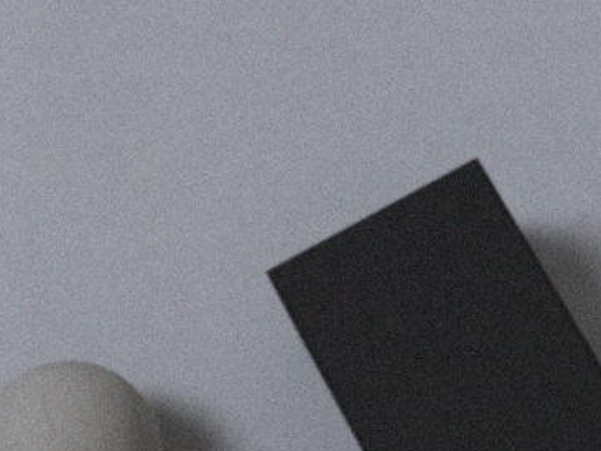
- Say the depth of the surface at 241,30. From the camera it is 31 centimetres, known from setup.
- 31 centimetres
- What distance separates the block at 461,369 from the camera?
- 26.4 centimetres
